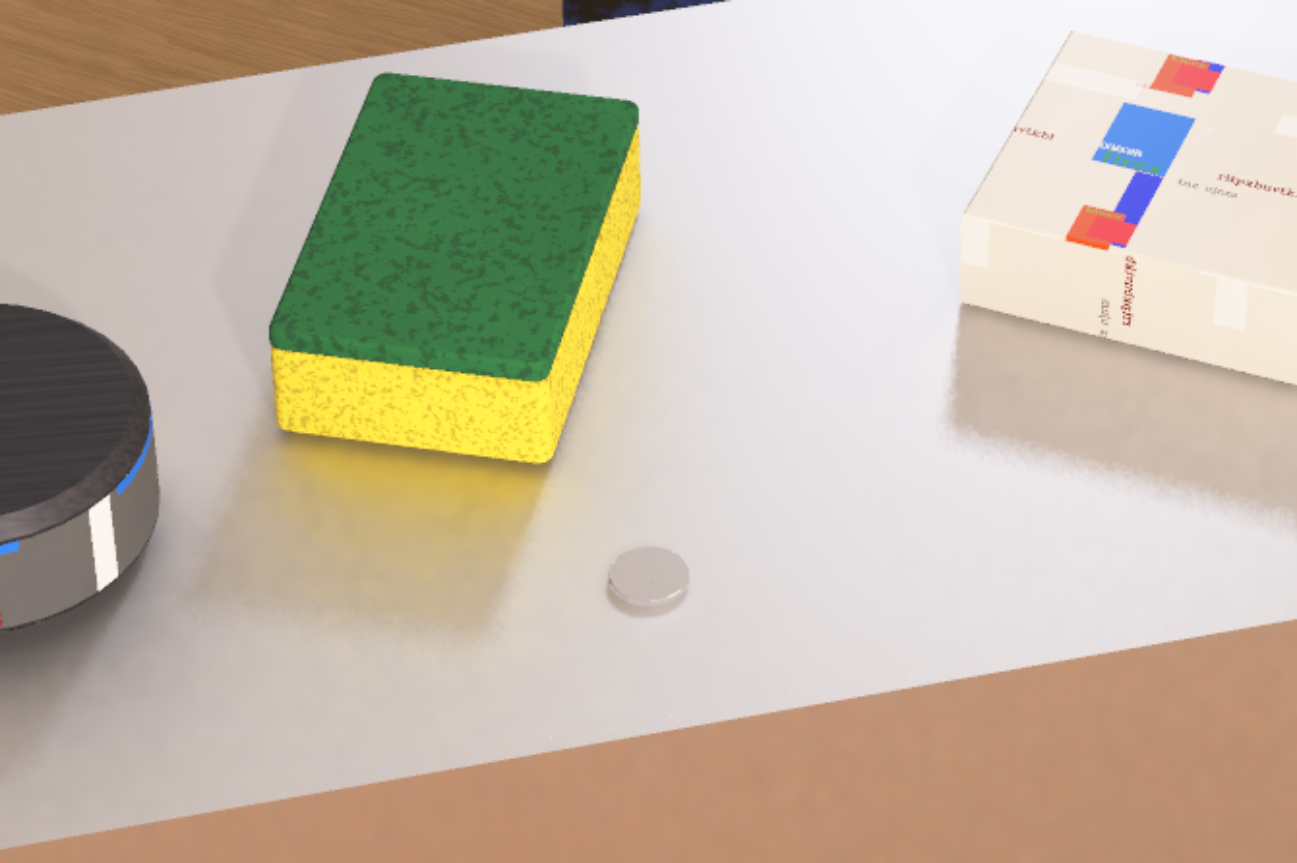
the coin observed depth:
117.1 cm
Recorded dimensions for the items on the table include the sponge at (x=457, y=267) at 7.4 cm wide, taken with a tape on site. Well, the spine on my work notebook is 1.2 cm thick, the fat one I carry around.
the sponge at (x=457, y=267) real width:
7.4 cm
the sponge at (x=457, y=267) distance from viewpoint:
118.2 cm
